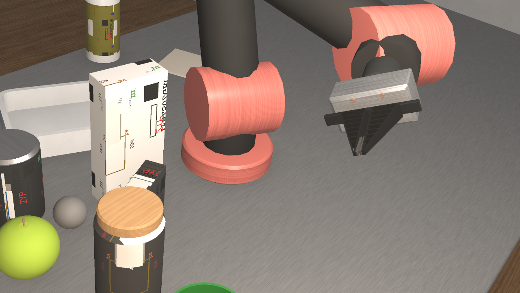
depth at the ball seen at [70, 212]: 76 cm
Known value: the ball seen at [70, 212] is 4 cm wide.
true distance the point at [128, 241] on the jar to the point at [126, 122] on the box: 20 cm
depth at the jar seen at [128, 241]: 58 cm
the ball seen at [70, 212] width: 4 cm
